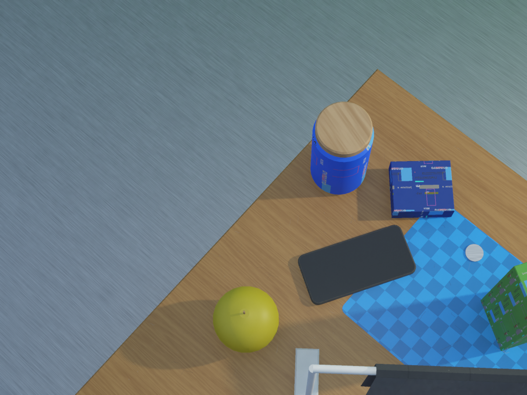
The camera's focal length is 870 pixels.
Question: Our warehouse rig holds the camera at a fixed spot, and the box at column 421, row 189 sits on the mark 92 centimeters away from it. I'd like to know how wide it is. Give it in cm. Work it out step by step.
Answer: Distance from the camera ≈ 92.0 cm, as given
Edges: (390, 189), (452, 188)
Apparent span = √((452 − 390)² + (189 − 188)²) = 62 px
Physical span = distance from the camera × apparent span ÷ focal length = 92.0 × 62 ÷ 870 = 6.6 cm
